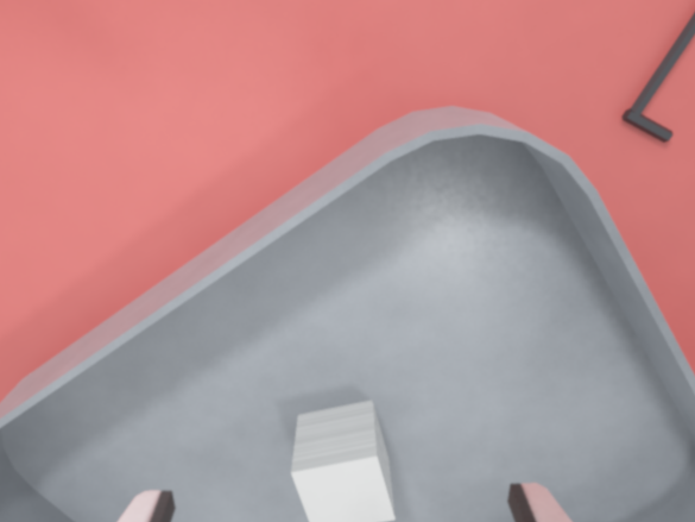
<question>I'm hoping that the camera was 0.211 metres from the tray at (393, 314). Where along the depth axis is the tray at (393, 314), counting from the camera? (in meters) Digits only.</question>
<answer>0.249</answer>
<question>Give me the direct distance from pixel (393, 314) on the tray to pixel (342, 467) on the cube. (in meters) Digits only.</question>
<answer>0.072</answer>
